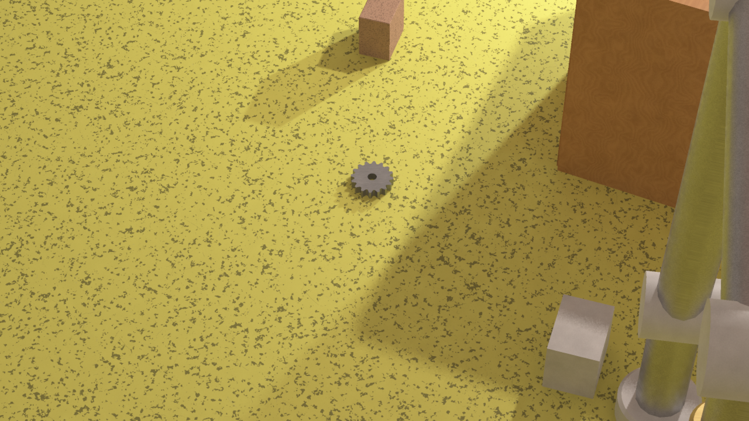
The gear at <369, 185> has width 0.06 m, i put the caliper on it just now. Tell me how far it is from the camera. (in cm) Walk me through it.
Physical span = 6.0 cm (your figure)
Opposite edges: (350, 180), (393, 180)
Apparent span = 393 - 350 = 43 px
Focal length ~ 1720 px
Distance = focal length * physical span / apparent span = 1720 * 6.0 / 43 = 240.0 cm
